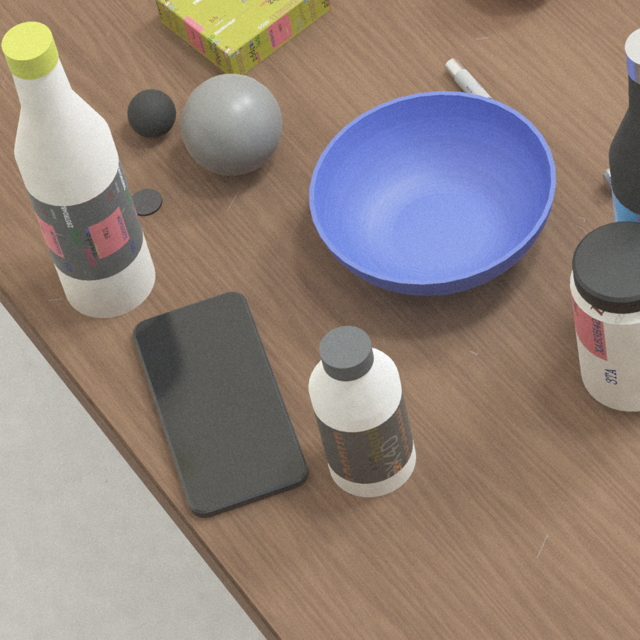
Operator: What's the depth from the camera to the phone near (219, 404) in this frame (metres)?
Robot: 1.69m
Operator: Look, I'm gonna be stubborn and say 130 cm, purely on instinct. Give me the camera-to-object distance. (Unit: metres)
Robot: 1.69m
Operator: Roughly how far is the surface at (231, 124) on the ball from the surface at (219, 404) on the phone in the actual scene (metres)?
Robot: 0.19m
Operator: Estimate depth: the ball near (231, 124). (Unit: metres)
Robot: 1.76m
